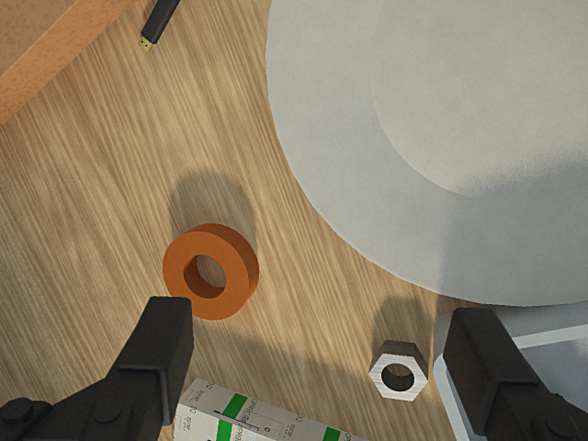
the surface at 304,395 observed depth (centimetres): 33.6
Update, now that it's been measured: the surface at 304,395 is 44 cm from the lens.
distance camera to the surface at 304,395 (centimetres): 44
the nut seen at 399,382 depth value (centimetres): 39.5
